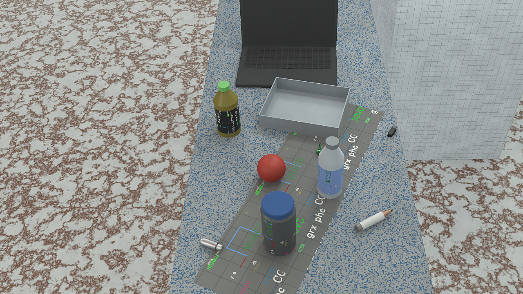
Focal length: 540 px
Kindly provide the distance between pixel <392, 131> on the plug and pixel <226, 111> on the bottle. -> approx 43.7 cm
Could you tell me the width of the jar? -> Around 7 cm, I'd say.
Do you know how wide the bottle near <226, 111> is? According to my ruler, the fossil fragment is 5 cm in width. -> It measures about 6.2 cm.
